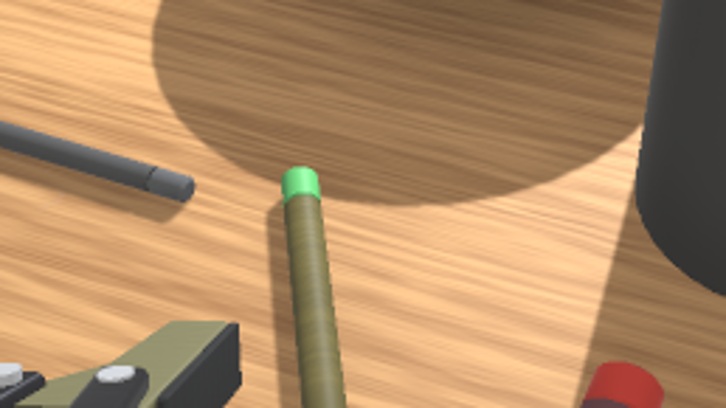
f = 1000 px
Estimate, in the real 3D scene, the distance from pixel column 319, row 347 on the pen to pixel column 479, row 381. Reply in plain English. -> The segment joining pixel column 319, row 347 on the pen and pixel column 479, row 381 has a length of 1.5 in.
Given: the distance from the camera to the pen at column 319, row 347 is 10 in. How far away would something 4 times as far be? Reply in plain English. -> It works out to 40 in.
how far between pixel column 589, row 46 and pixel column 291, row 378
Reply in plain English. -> A straight line from pixel column 589, row 46 to pixel column 291, row 378 would be 6.1 in long.
